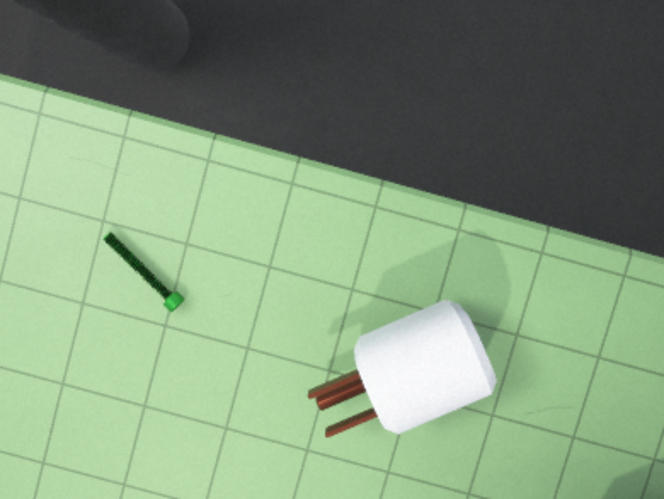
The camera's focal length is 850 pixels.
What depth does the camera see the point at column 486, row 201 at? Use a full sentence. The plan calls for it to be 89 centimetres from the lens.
The z-distance from the camera to the point at column 486, row 201 is 104.8 centimetres.
